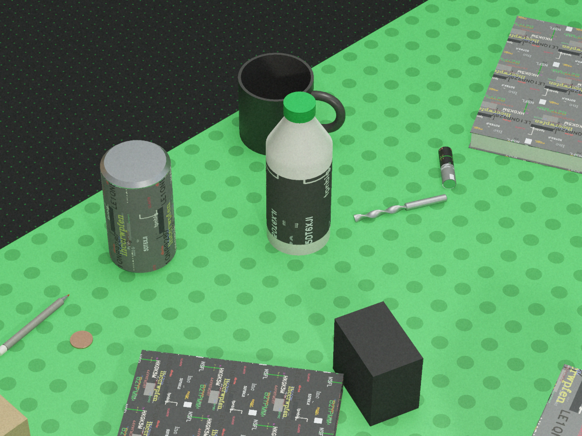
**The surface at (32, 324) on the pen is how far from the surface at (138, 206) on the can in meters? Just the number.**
0.15

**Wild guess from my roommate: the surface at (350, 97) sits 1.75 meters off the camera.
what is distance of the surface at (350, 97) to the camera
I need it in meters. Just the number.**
1.77

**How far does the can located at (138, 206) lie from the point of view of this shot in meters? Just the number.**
1.51

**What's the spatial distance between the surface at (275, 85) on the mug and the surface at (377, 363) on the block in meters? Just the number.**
0.43

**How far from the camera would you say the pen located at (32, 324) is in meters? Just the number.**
1.53

